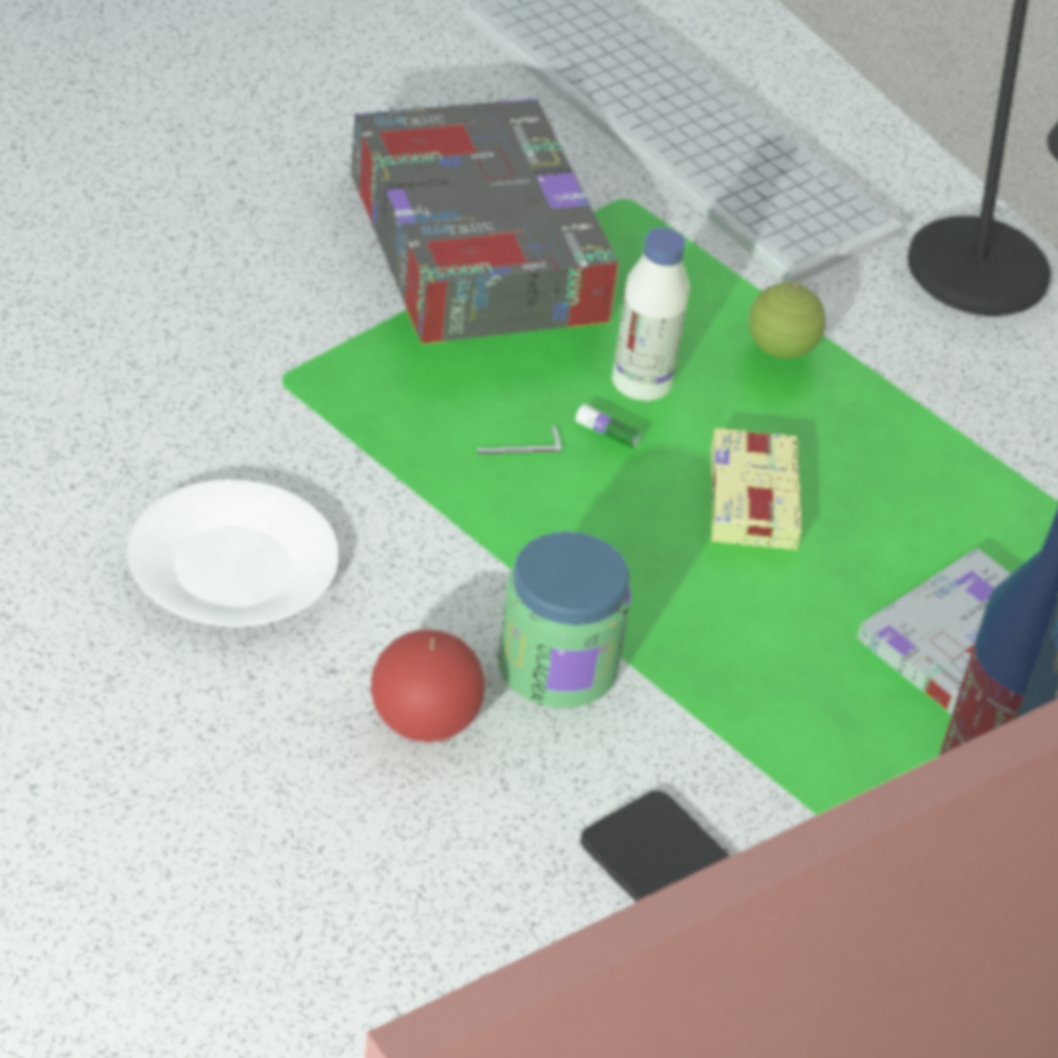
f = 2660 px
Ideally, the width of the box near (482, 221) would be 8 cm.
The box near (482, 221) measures 17 cm across.
